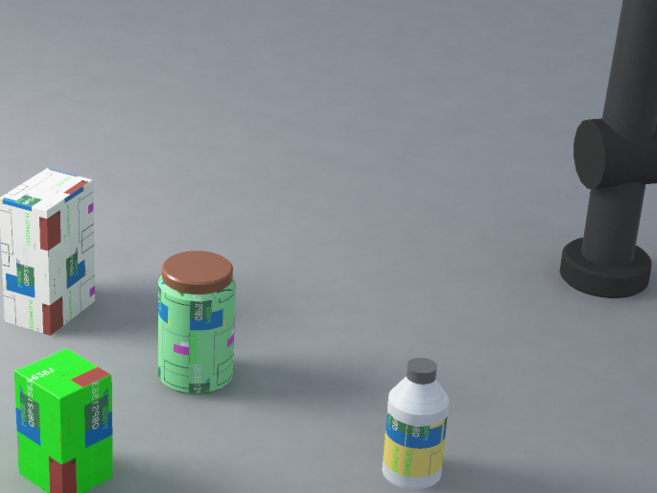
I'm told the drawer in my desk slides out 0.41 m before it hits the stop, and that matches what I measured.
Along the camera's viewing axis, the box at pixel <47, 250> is 1.75 m out.
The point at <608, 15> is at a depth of 3 m.
